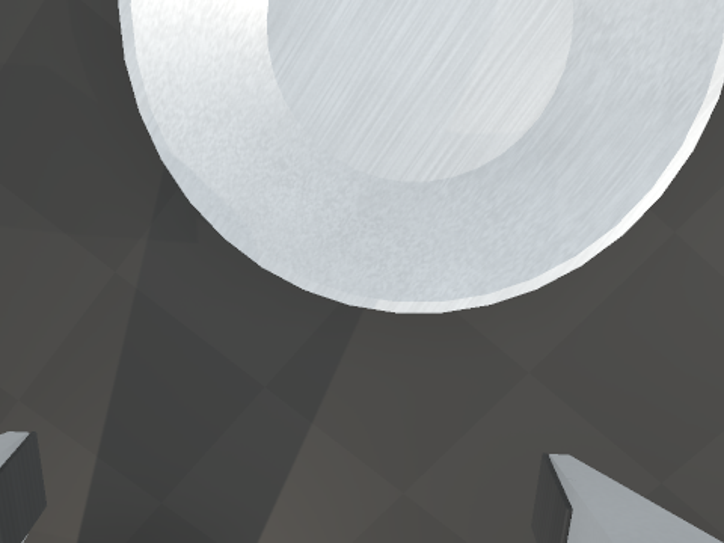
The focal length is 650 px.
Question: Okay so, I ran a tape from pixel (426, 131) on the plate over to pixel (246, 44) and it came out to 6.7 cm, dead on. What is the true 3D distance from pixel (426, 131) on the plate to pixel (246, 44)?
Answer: 6.7 cm.

